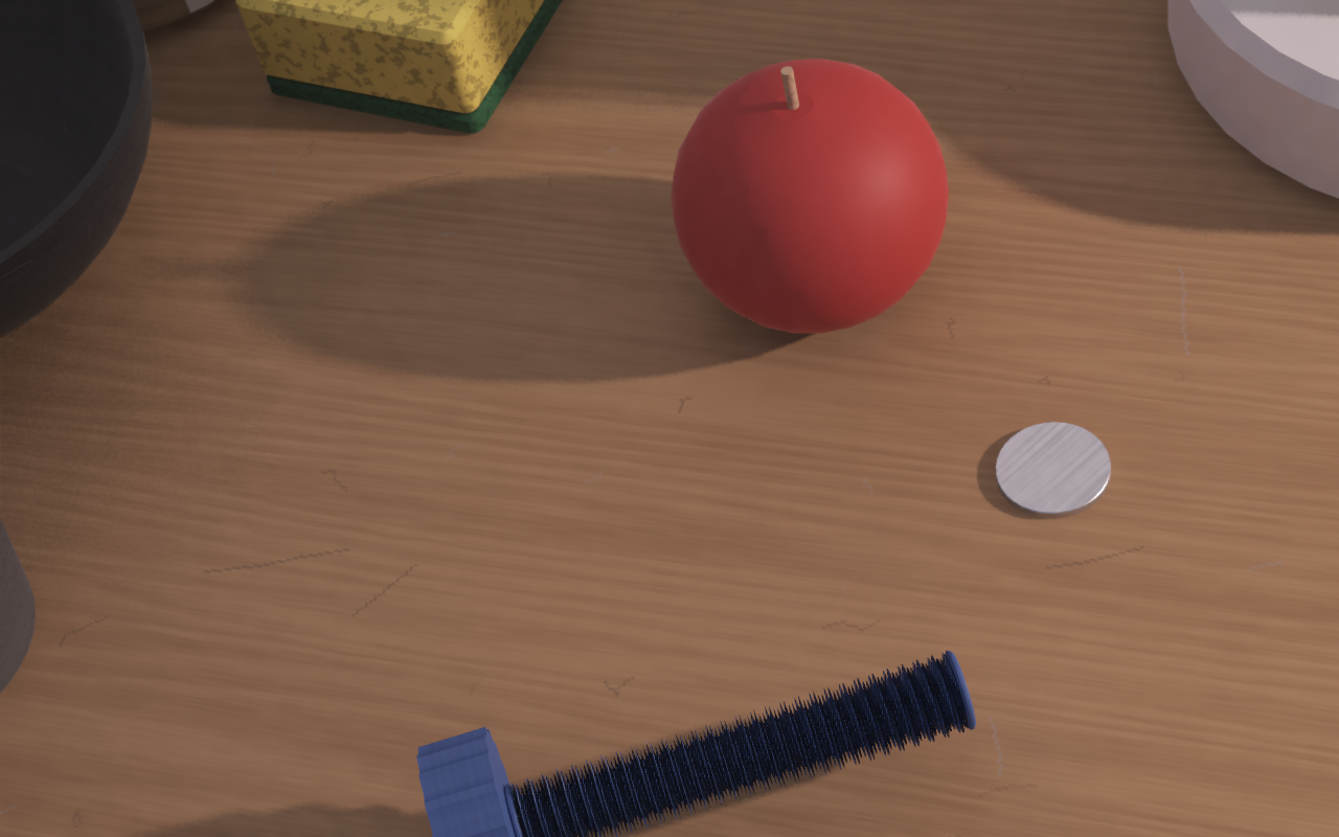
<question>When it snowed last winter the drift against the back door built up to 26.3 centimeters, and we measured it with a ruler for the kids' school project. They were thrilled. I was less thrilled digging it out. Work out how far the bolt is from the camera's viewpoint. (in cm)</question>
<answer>46.7</answer>
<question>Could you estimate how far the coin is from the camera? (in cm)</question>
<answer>52.2</answer>
